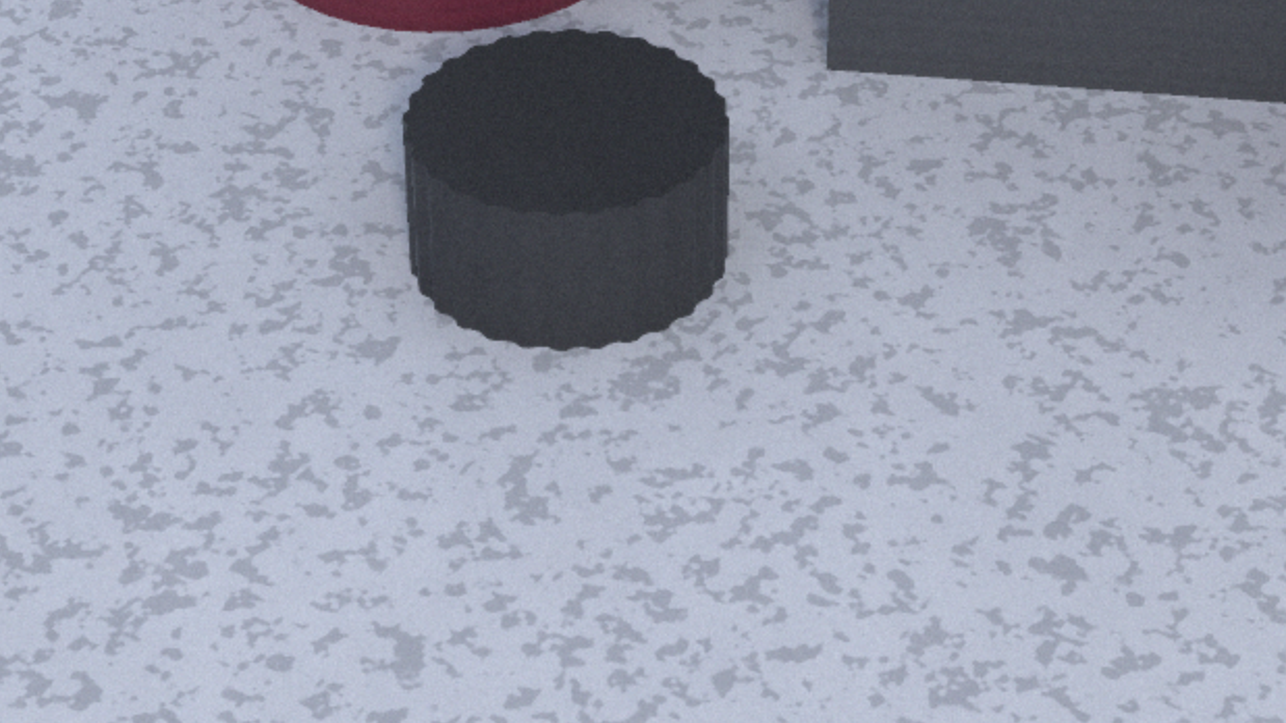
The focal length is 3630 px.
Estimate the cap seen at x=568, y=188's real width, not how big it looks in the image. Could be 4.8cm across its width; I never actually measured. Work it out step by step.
Depth ≈ 47.0 cm
Edge pixels: (406, 190), (728, 190)
Apparent size = 728 - 406 = 322 px
Actual size = depth * apparent size / focal length = 47.0 * 322 / 3630 = 4.2 cm
